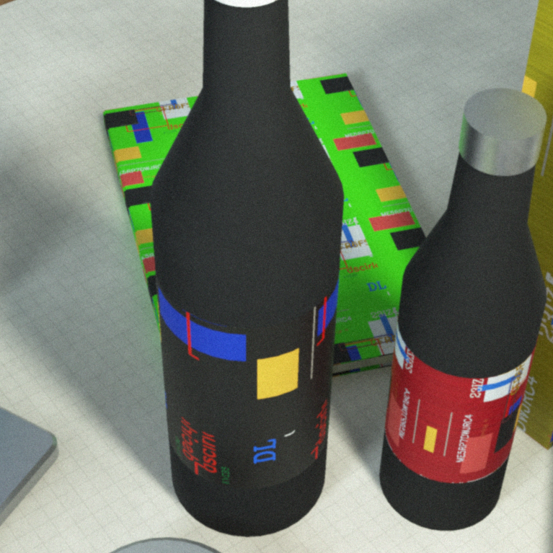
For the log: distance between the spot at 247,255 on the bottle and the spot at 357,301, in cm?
23.4
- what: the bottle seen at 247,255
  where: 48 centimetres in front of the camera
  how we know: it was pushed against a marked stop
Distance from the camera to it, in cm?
48
